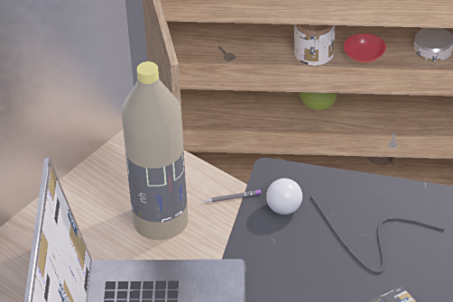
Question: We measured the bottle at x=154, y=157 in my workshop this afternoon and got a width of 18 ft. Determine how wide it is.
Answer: About 0.3 ft, going by the photo. Is 18 ft a typo?

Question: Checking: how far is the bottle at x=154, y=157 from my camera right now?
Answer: About 7.5 ft.

